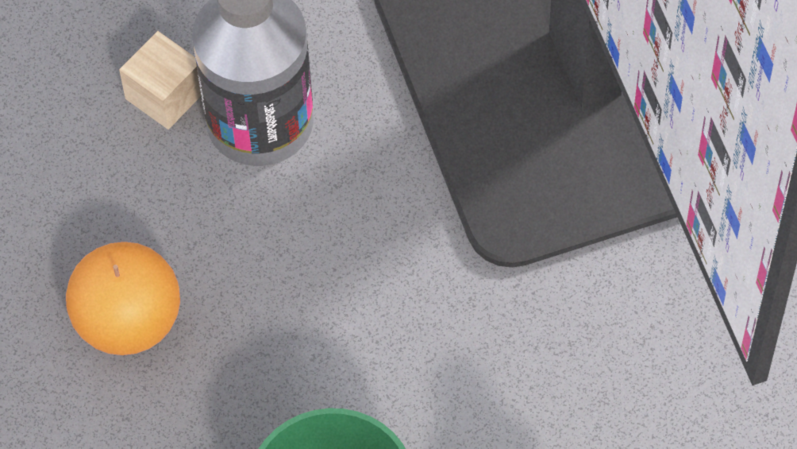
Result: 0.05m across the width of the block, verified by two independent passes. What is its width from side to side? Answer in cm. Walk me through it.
Actual span ~ 5.0 cm (your figure)
There's nothing to calculate: the width is 5.0 cm.
